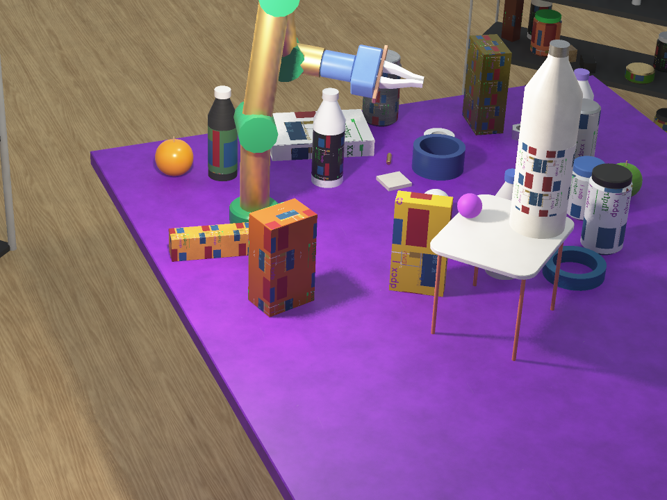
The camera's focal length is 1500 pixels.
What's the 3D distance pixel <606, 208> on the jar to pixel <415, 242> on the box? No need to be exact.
about 0.4 m
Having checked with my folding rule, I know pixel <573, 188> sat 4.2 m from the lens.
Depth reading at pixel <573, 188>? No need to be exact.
4.2 m
